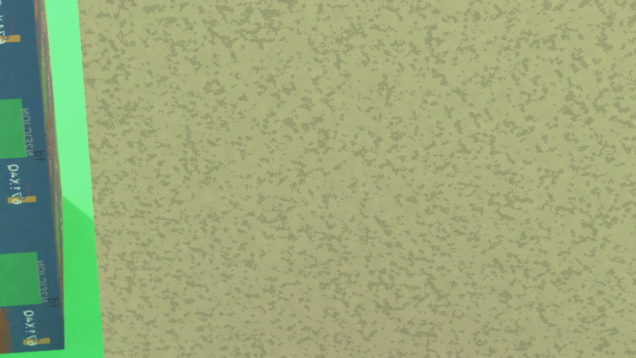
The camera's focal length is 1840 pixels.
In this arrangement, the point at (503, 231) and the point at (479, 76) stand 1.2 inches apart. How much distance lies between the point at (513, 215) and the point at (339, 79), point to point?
1.5 inches

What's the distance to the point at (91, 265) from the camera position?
15.8 inches

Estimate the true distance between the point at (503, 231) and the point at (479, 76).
1.2 inches

